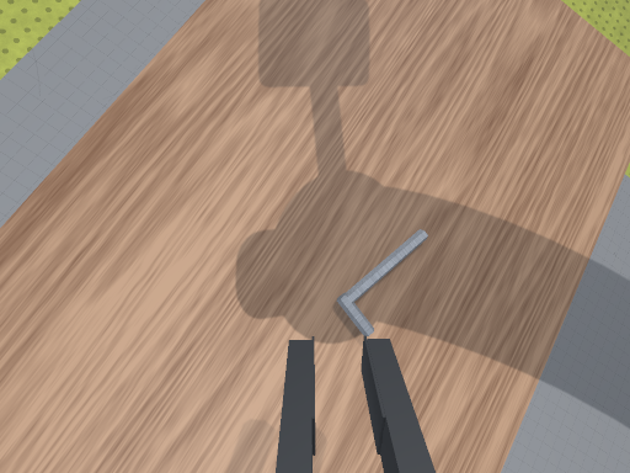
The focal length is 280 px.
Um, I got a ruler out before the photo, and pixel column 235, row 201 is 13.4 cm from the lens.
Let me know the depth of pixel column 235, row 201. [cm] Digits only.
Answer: 13.4
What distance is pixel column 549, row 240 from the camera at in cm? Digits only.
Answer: 16.2
